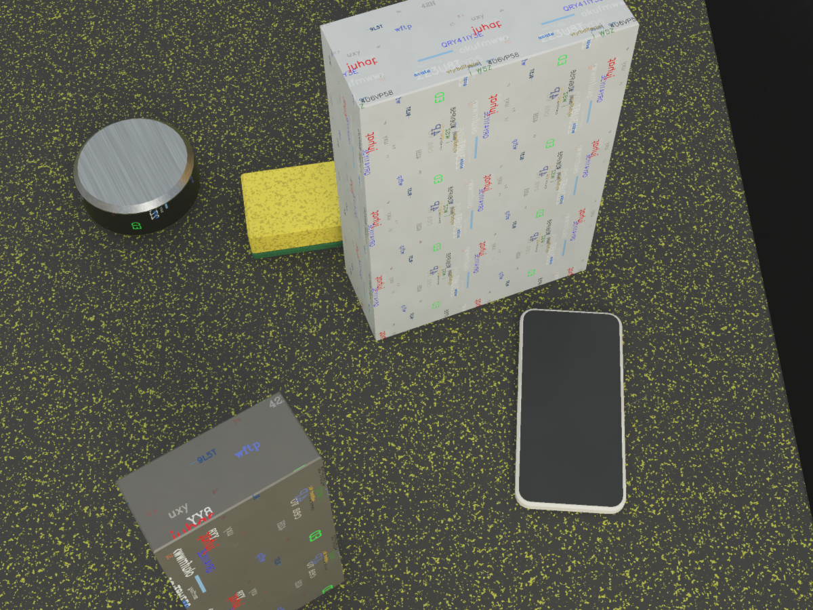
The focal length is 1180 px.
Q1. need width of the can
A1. 3.3 inches wide.

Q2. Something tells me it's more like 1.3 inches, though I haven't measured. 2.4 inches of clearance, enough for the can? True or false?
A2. False

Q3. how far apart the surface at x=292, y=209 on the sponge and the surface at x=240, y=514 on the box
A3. About 12.3 inches apart.

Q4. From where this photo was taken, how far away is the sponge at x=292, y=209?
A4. Roughly 32.1 inches.

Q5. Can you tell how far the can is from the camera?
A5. It's 32.4 inches away.

